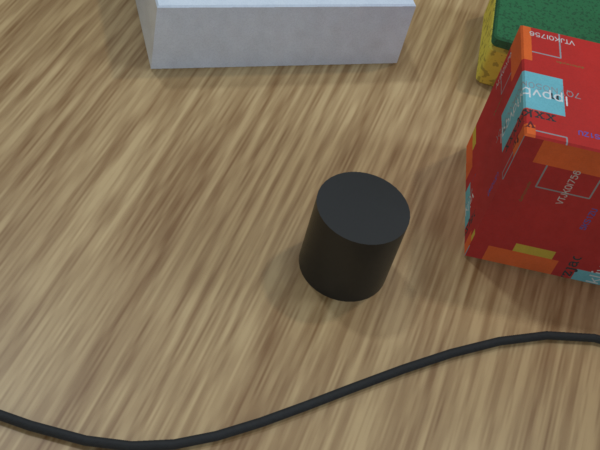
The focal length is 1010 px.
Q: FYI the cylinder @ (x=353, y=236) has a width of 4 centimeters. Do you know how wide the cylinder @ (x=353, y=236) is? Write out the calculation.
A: Physical size = 4.0 cm, as given
So the width is 4.0 cm.
